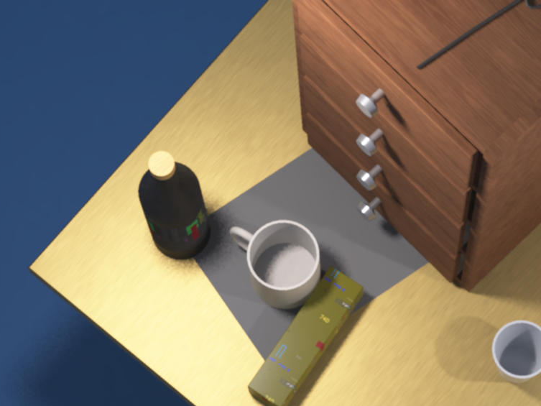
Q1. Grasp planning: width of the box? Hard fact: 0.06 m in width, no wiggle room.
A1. 0.06 m

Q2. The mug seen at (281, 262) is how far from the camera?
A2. 3.25 m

